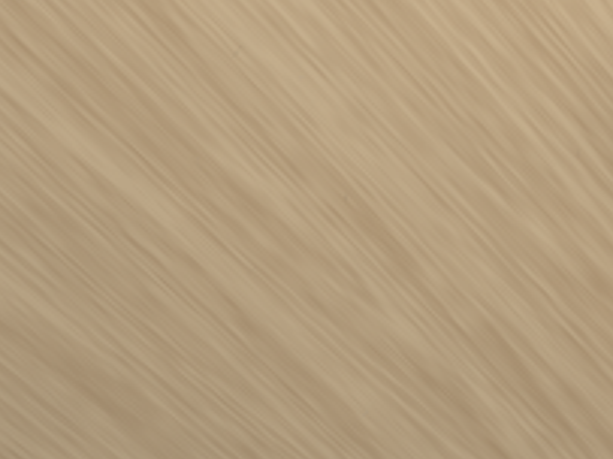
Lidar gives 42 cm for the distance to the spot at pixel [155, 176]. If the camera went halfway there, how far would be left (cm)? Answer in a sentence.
That comes to 21 cm.
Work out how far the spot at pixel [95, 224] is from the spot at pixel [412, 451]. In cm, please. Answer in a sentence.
Measured point to point, the spot at pixel [95, 224] and the spot at pixel [412, 451] are 15.1 cm apart.
